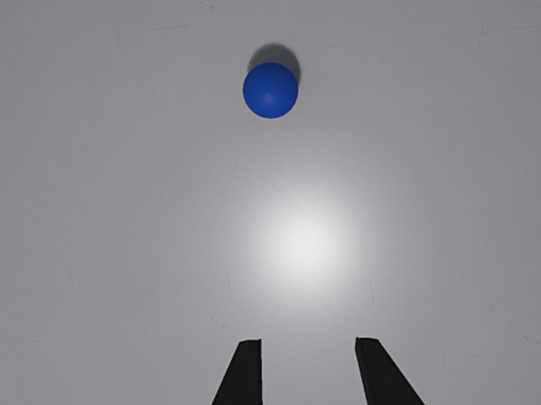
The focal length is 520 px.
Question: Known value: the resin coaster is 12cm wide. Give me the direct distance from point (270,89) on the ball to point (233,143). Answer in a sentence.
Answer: I'd say 7cm.

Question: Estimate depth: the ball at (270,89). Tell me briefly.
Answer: Estimated at 36cm.

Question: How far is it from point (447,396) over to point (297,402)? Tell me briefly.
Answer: Approximately 13cm.

